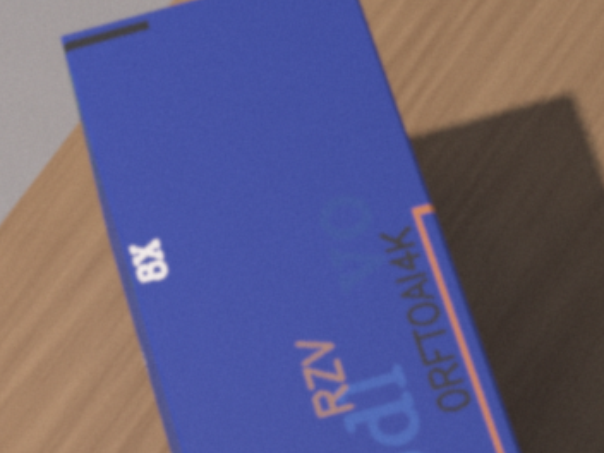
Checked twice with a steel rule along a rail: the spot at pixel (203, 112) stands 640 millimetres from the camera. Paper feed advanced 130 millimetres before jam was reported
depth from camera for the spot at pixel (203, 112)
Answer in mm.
640 millimetres
